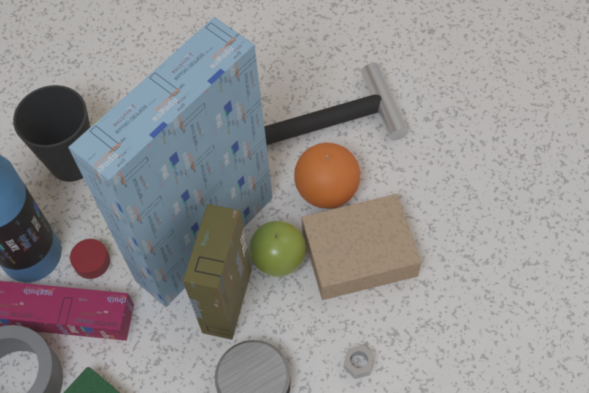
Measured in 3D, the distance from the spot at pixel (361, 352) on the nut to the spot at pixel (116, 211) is 0.341 meters.
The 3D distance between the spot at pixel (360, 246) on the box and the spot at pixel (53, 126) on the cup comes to 0.428 meters.
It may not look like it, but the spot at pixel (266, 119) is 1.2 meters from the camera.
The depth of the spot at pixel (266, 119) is 1.2 meters.
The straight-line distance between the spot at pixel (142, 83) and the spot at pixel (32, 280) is 0.376 meters.
